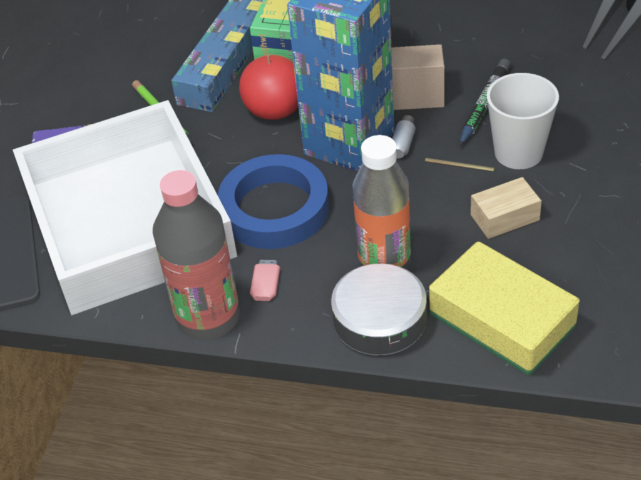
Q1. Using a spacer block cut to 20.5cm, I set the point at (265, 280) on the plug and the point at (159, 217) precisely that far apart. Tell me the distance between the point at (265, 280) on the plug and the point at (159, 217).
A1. 20.5cm

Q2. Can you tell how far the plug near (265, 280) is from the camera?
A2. 148.4cm

